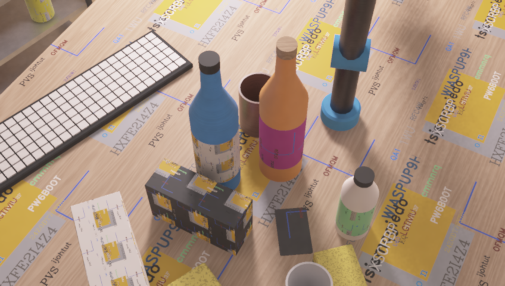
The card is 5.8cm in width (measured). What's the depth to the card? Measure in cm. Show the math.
Actual size = 5.8 cm (from the question)
Opposite edges: (277, 233), (309, 229)
Apparent size = sqrt((309 - 277)**2 + (233 - 229)**2) = 32 px
Focal length ~ 640 px
Distance = focal length * actual size / apparent size = 640 * 5.8 / 32 = 116.0 cm
